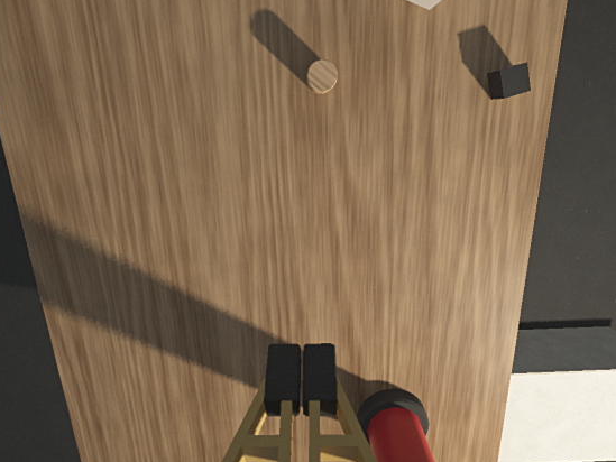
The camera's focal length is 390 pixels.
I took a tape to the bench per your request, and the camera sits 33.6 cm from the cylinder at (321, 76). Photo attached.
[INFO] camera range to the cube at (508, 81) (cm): 34.7
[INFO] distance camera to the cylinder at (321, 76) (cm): 33.6
